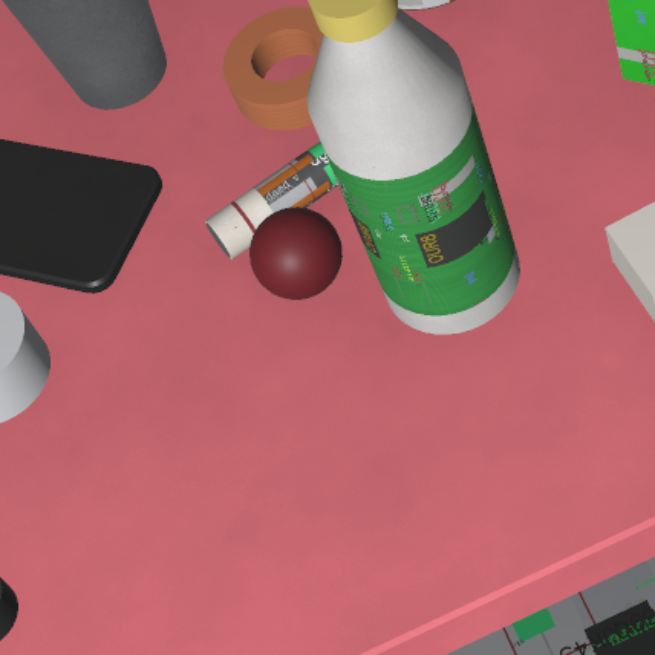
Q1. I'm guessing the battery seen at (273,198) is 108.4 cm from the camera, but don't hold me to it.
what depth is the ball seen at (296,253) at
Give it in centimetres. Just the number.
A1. 75.5

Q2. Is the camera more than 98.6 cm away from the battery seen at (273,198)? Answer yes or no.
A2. No.

